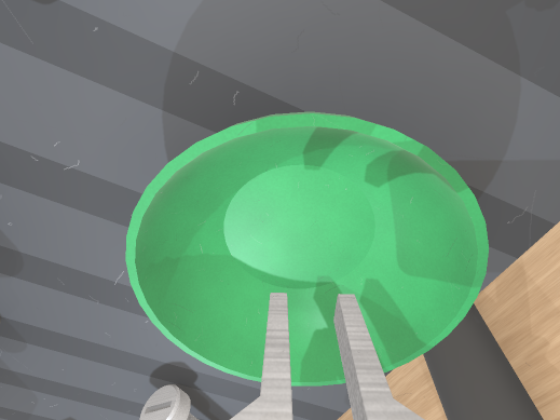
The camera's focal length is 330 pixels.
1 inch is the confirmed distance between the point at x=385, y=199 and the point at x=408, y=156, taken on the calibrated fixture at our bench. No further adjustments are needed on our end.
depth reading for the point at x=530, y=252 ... 12.4 inches.
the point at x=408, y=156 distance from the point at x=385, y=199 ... 1 inch.
